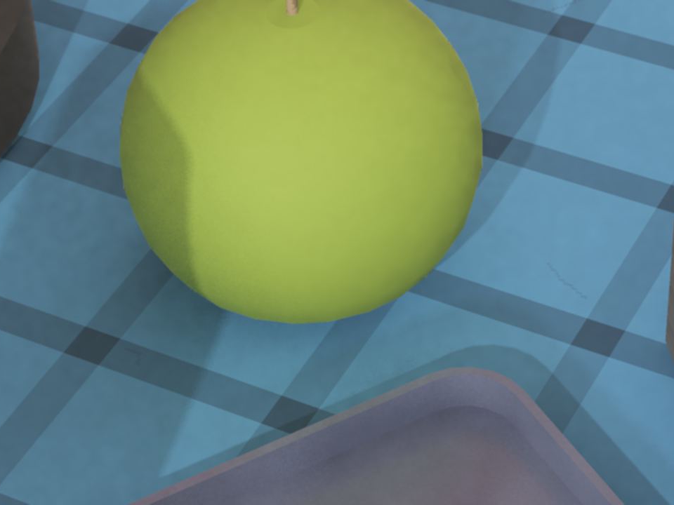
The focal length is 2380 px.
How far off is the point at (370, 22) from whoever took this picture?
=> About 51 cm from the camera.
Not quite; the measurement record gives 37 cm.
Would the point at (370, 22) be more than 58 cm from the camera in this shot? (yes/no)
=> No.
